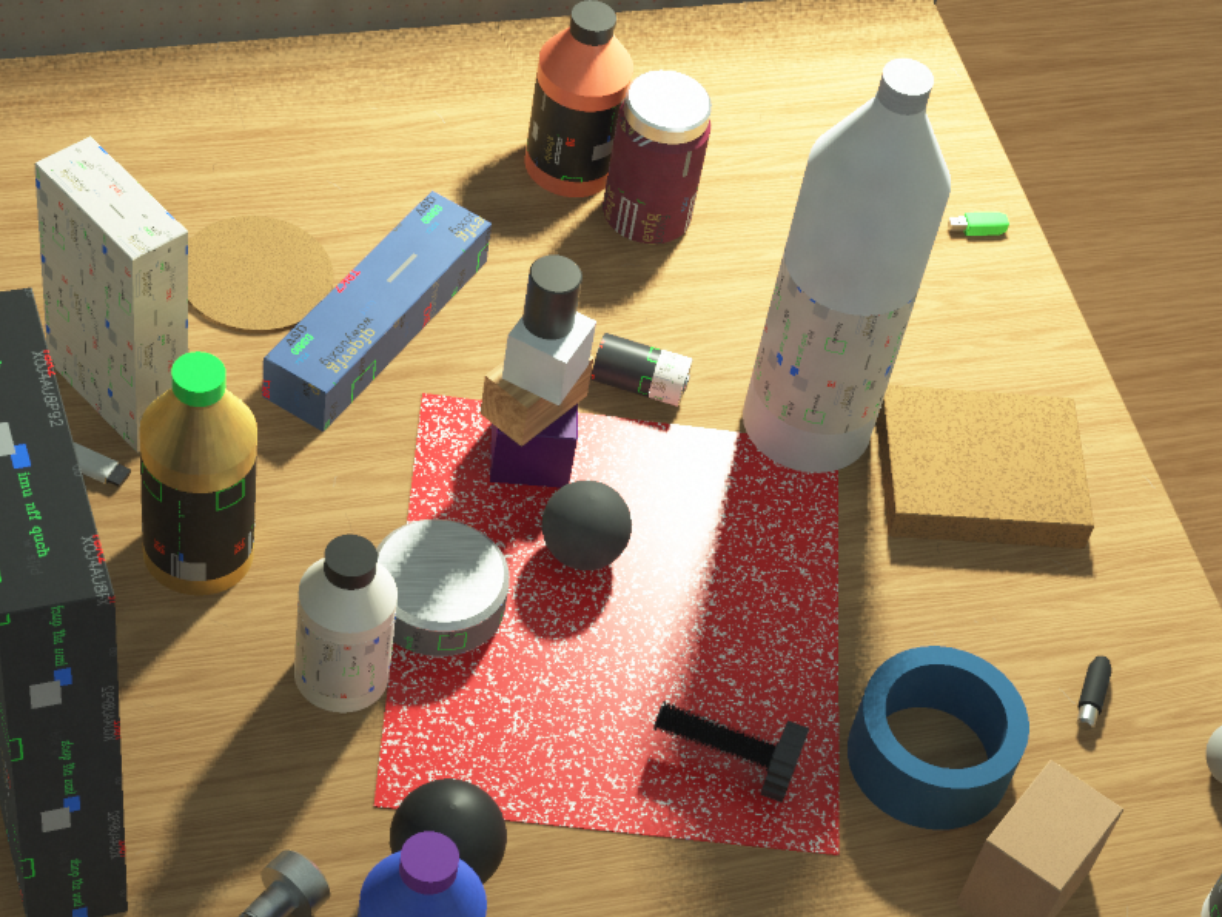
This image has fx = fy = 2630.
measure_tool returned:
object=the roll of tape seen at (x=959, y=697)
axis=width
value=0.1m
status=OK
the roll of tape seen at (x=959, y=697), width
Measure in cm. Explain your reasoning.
Real span: about 10.0 cm, as given
There's nothing to calculate: the width is 10.0 cm.
